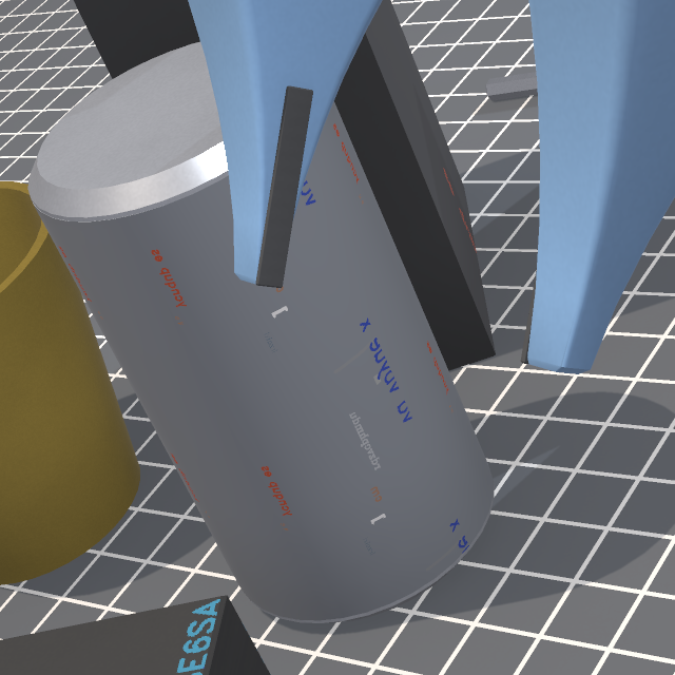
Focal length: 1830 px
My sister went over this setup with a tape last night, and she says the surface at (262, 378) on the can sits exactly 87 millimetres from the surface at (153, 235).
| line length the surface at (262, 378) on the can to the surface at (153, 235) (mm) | 87 |
